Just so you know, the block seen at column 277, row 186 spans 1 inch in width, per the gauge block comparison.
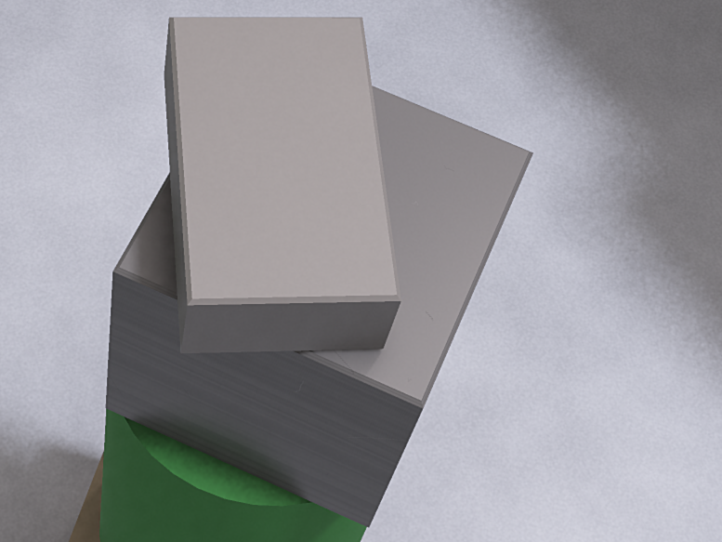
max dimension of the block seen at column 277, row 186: 1.7 inches.
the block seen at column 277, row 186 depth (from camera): 7.6 inches.
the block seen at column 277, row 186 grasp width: 1 inch.
